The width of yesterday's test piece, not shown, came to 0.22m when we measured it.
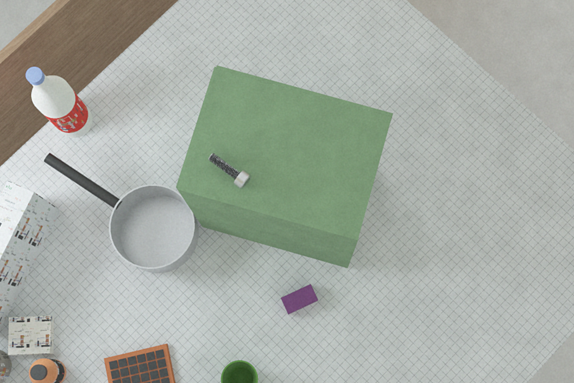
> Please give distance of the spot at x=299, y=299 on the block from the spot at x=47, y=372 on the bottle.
approximately 0.51m
